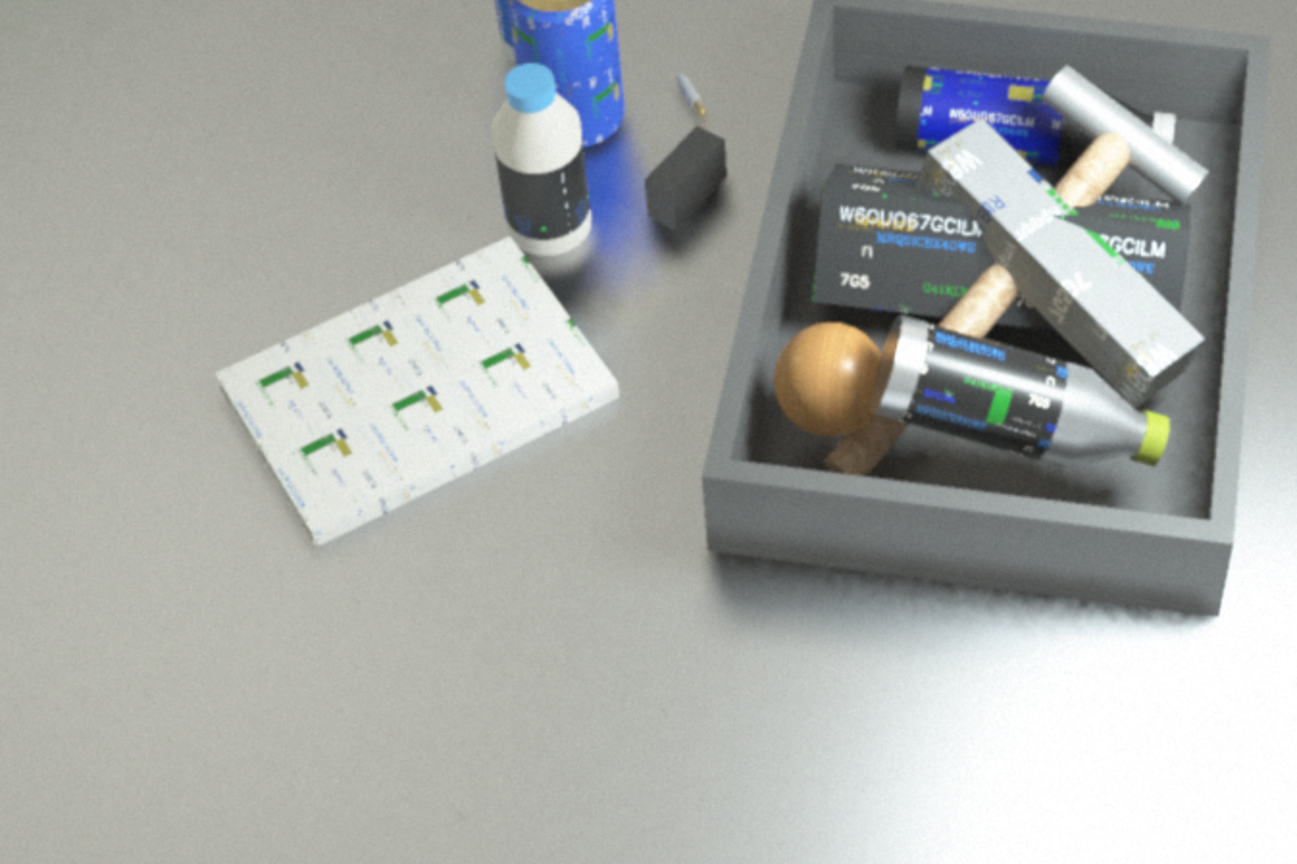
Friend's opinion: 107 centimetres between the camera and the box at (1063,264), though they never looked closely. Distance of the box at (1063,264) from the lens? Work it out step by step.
Physical size ≈ 20.1 cm
Endpoints: (940, 144), (1174, 378)
Size in the image = √((1174 - 940)² + (378 - 144)²) = 331 px
Focal length ≈ 2630 px
Depth = focal length · physical size / size in the image = 2630 · 20.1 / 331 = 159.7 cm
